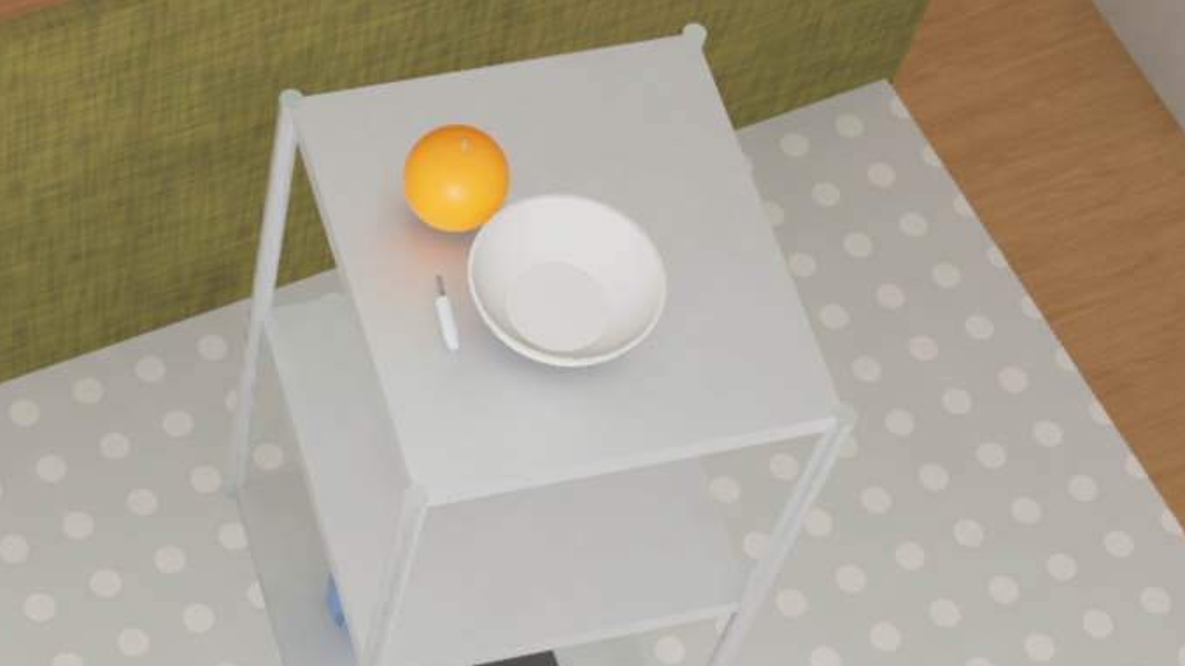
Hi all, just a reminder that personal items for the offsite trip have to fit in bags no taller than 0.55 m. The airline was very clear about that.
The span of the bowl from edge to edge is 0.13 m.
